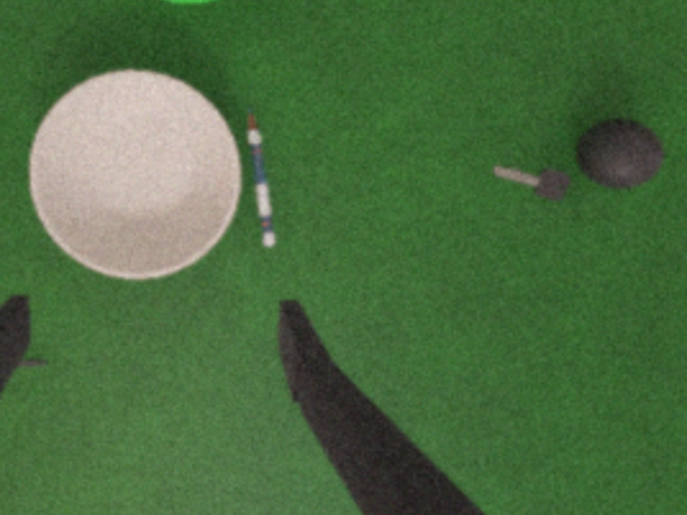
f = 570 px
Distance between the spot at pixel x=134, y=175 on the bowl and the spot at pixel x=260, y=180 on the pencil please My estimate is 9.1 centimeters.
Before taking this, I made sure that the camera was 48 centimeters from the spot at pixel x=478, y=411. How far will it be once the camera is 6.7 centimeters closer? It works out to 41.3 centimeters.
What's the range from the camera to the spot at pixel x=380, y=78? Depth: 38.3 centimeters.
